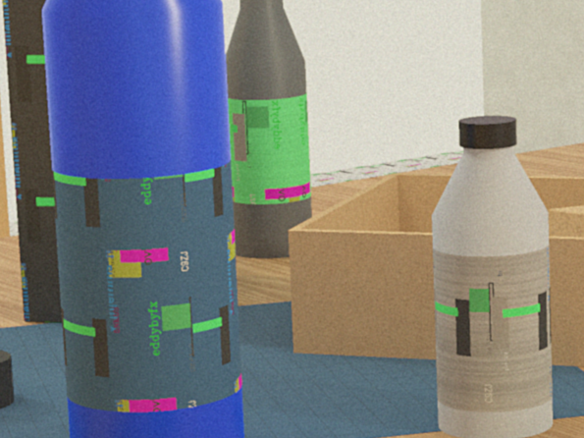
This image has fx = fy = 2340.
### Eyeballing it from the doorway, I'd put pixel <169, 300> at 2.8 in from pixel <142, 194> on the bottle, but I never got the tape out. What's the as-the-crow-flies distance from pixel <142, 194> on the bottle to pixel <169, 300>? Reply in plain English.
The distance is about 2.1 in.

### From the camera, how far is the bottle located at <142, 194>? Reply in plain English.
Maybe 44.1 in.

